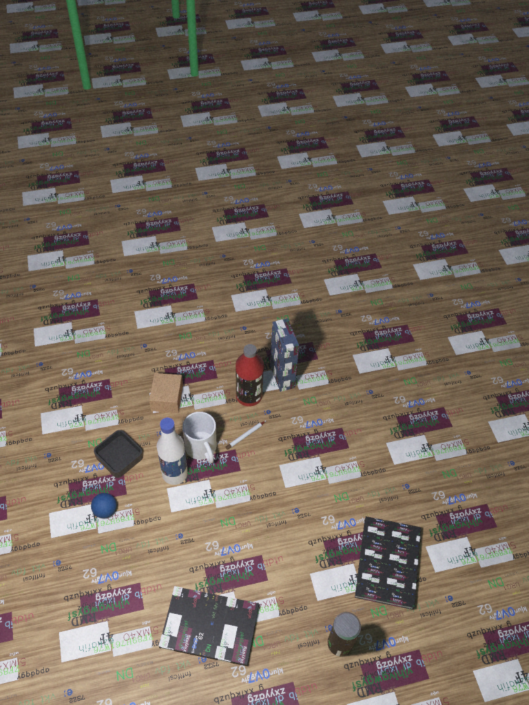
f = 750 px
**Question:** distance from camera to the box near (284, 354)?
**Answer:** The box near (284, 354) sits about 1.77 m away.

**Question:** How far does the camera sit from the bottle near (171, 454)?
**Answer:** The bottle near (171, 454) sits about 1.63 m away.

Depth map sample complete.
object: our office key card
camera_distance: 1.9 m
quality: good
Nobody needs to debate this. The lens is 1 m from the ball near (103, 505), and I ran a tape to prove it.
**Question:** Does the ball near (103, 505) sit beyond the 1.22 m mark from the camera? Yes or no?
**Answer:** No

